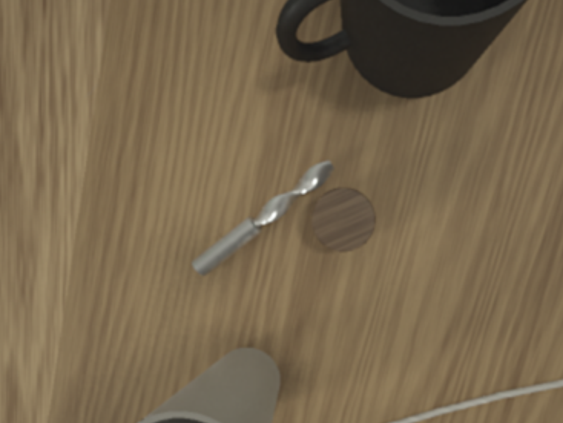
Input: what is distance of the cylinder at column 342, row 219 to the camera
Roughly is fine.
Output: approximately 22 centimetres
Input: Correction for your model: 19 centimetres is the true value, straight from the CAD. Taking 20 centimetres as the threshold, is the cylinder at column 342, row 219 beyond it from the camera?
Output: no
